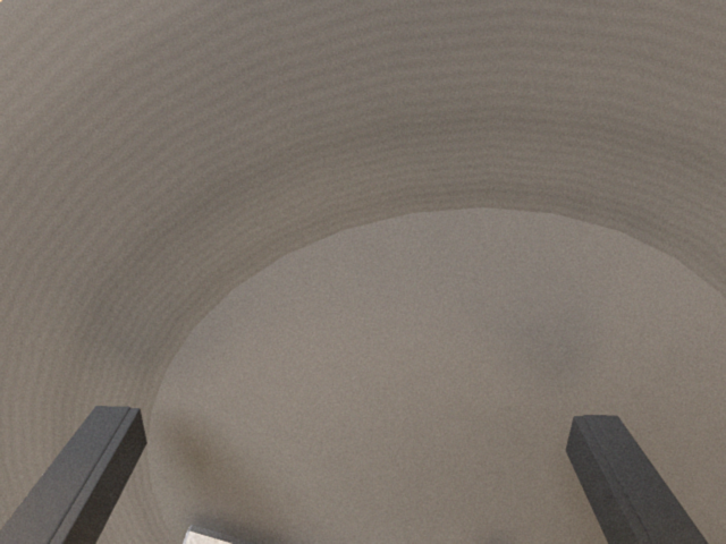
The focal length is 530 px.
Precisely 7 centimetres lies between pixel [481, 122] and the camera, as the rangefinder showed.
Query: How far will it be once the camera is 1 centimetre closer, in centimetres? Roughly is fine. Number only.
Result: 6
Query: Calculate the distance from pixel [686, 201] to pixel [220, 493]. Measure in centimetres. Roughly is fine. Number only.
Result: 10
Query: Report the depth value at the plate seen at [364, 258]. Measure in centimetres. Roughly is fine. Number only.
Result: 8
